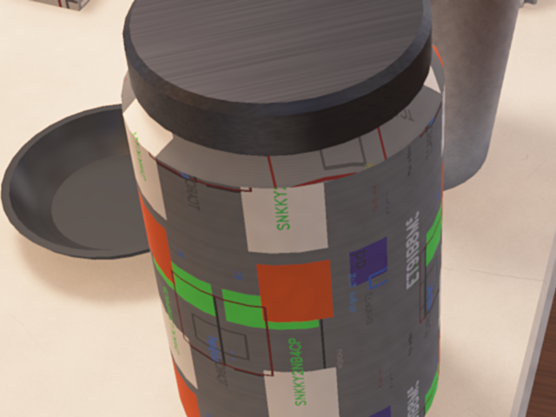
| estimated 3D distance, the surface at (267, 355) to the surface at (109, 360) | 9.3 centimetres |
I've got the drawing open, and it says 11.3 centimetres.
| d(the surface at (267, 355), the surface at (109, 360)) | 11.3 centimetres |
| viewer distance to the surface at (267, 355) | 39.7 centimetres |
